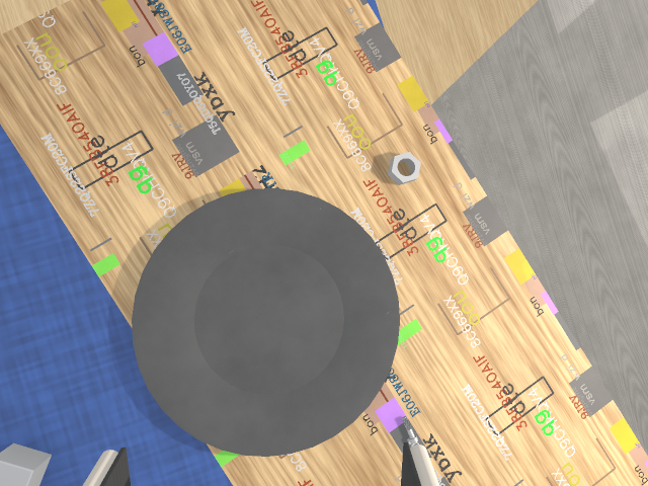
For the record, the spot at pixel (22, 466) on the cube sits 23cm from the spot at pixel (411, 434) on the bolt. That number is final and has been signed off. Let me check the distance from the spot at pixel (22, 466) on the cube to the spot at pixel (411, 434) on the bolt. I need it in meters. 0.23 m
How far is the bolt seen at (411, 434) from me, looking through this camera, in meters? 0.3 m
